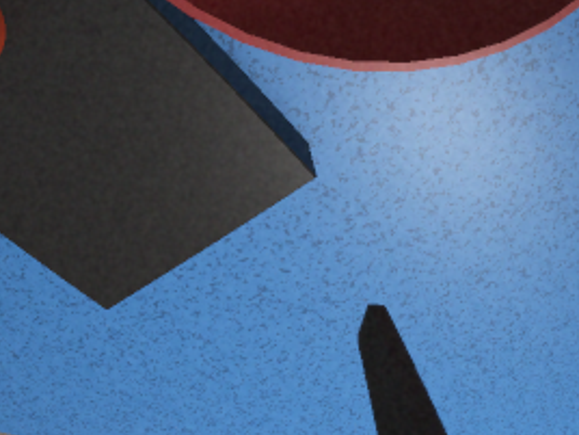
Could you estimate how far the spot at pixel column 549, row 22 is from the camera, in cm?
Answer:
15.7 cm
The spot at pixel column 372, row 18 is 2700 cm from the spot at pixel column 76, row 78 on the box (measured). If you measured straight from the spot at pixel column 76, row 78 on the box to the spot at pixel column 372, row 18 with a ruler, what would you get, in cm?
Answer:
About 10.2 cm, going by the photo. Is 2700 cm a typo?
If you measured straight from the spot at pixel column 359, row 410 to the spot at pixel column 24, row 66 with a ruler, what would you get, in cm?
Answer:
32 cm
